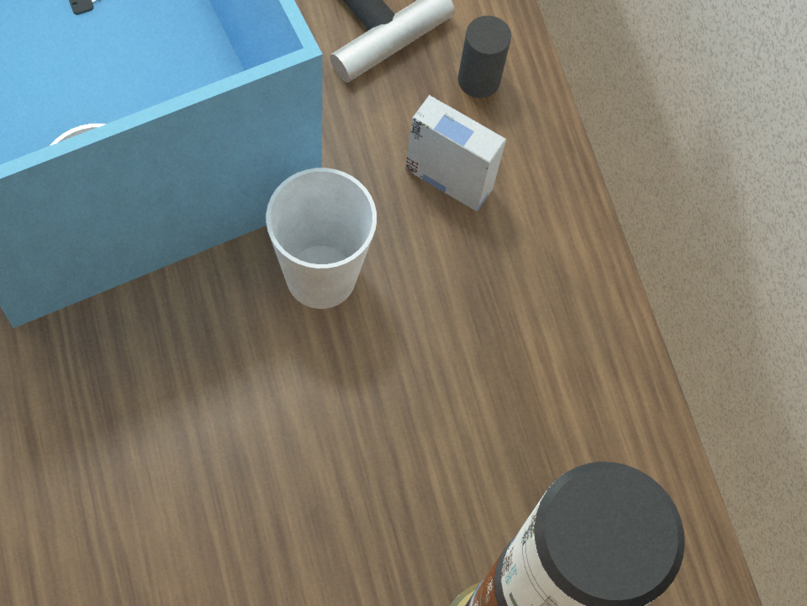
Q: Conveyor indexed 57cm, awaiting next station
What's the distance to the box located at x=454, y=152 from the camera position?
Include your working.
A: Physical span ≈ 7.5 cm
Opposite edges: (411, 128), (495, 177)
Span in pixels = √((495 − 411)² + (177 − 128)²) = 97 px
Focal length ≈ 1340 px
Distance from the camera = focal length × physical span ÷ span in pixels = 1340 × 7.5 ÷ 97 = 103.6 cm
